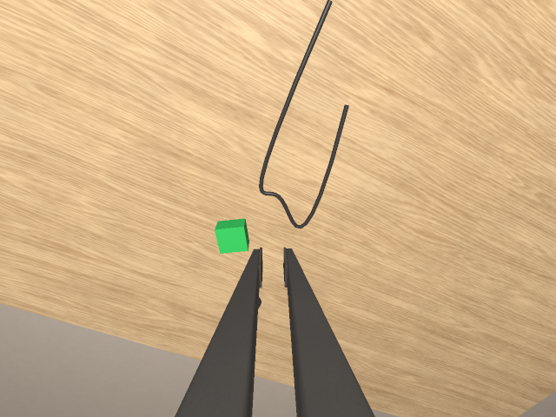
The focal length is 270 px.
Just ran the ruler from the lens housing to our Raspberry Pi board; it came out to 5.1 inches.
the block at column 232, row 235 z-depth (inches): 15.8
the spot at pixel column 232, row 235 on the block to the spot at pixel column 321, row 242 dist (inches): 5.9
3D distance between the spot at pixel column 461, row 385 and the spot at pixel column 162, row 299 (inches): 27.8
